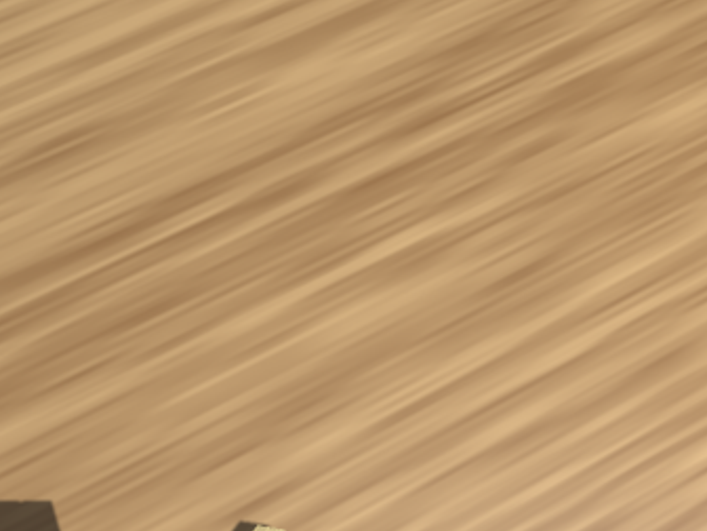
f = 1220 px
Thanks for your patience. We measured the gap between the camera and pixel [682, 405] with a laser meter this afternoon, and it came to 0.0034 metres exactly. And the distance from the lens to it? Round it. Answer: 0.0034 metres can't be right. It looks like about 0.27 metres.
